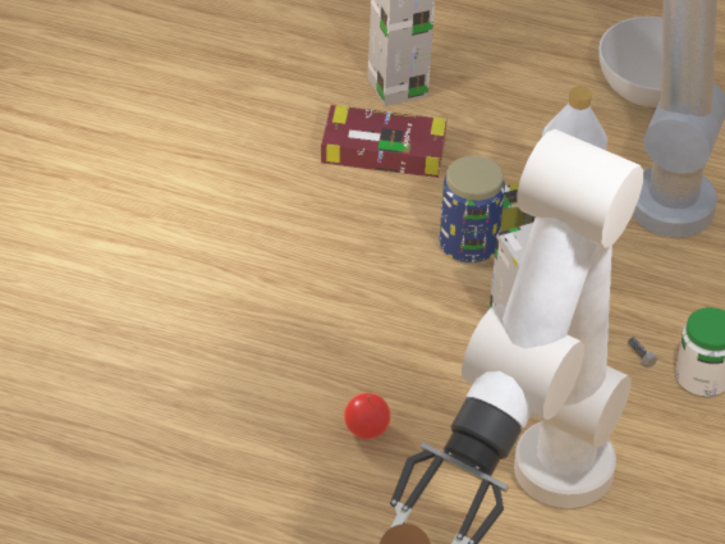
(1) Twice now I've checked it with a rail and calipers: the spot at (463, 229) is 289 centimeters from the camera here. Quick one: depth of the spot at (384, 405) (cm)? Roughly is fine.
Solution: approximately 270 centimeters
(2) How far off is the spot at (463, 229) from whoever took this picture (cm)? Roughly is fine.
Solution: 289 centimeters
